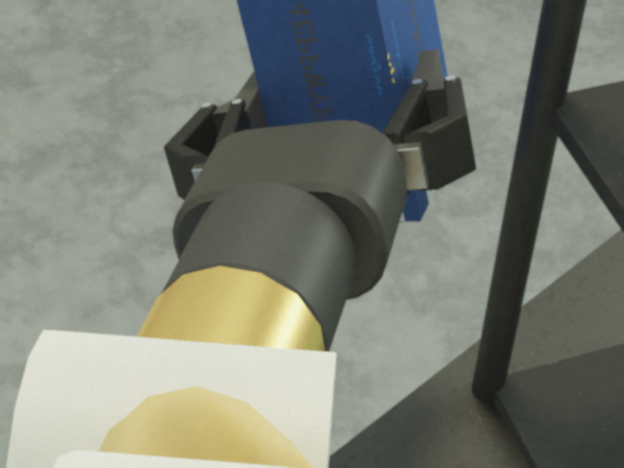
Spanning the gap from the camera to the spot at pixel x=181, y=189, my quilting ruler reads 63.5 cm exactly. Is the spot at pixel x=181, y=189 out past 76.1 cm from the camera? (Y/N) N
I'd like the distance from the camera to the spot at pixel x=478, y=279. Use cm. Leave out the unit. 182.4
